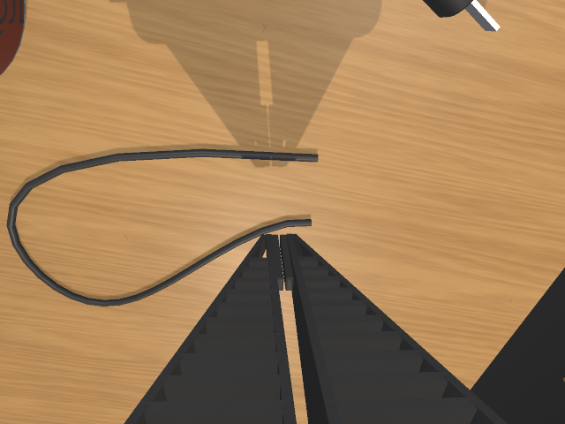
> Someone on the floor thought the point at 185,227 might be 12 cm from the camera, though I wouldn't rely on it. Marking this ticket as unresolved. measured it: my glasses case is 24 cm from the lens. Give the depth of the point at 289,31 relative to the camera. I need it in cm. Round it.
13 cm
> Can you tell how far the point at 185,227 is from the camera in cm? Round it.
16 cm
